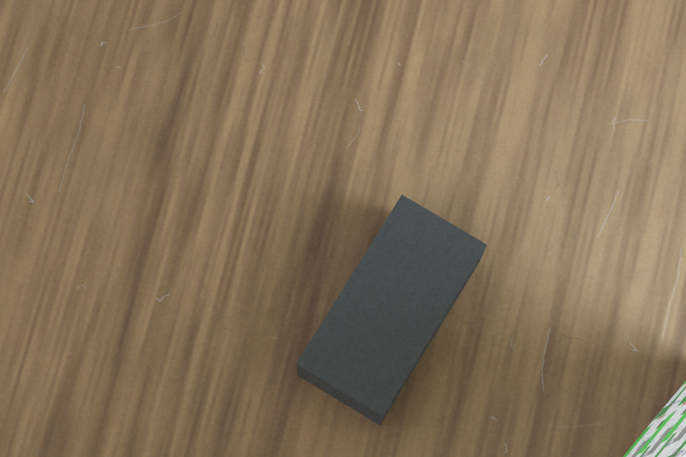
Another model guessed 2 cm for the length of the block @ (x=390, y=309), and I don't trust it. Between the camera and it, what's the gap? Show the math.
Actual span ≈ 10.2 cm
Opposite edges: (336, 398), (444, 220)
Apparent span = sqrt((444 - 336)^2 + (398 - 220)^2) = 208 px
Focal length ≈ 1560 px
Depth = focal length * actual span / apparent span = 1560 * 10.2 / 208 = 76.5 cm
